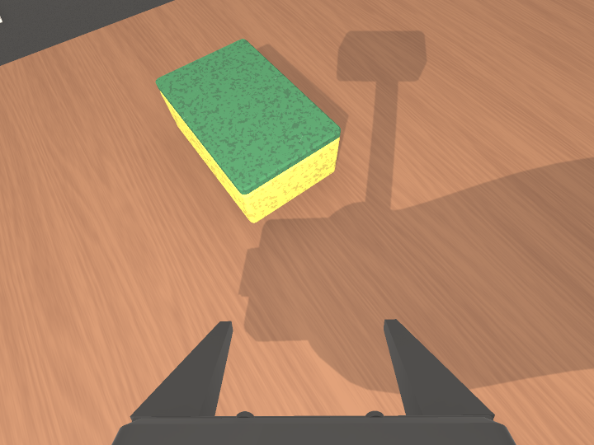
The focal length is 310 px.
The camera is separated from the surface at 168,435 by 7 centimetres.
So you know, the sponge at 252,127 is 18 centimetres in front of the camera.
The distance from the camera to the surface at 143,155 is 23 centimetres.
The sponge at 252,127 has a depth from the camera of 18 centimetres.
